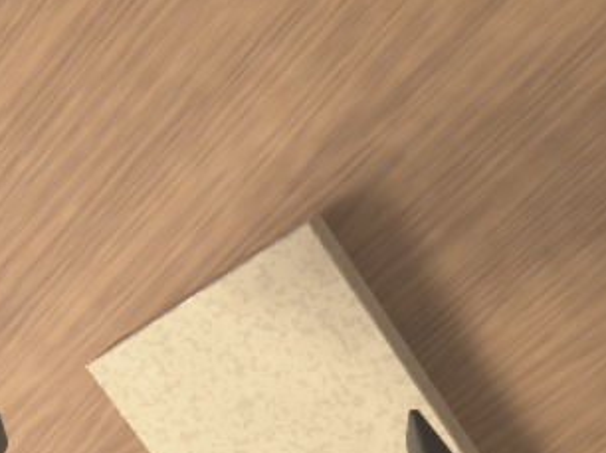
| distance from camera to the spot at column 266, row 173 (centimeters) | 22 |
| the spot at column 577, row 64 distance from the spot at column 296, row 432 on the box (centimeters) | 15 |
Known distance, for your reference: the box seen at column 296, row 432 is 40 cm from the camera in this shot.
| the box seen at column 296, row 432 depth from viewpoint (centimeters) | 40 |
